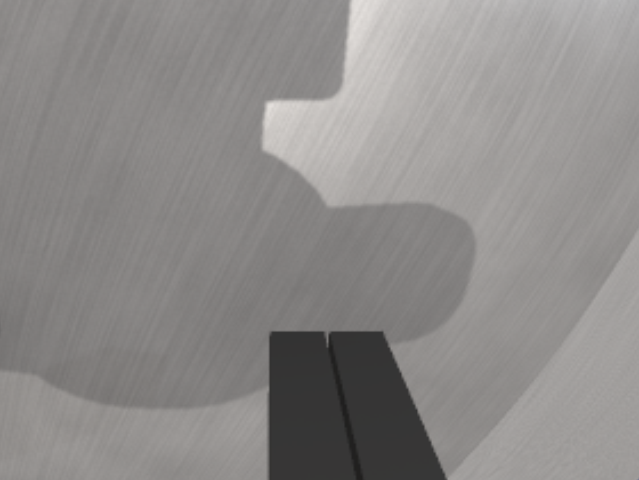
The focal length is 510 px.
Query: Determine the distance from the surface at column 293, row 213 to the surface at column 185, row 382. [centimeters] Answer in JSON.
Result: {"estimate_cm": 5.7}
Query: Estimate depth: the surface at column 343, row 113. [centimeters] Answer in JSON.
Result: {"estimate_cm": 10.8}
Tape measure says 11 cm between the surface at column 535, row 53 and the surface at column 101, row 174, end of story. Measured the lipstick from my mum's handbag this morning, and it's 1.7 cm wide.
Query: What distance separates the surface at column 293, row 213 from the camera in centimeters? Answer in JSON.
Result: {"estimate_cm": 11.8}
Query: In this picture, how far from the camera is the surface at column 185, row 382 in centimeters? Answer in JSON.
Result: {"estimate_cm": 13.4}
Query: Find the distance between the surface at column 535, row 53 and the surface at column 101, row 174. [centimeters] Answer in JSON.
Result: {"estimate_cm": 11}
